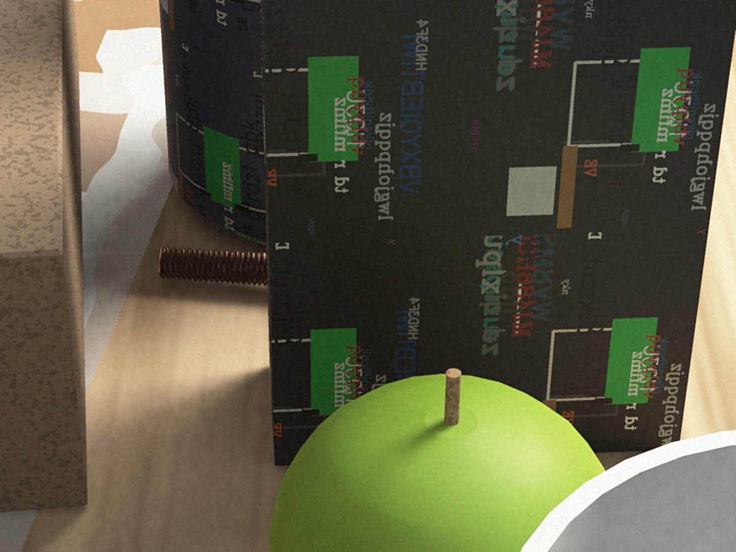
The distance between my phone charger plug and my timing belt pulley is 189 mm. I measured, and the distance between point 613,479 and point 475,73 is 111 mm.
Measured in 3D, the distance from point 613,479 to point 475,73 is 111 mm.
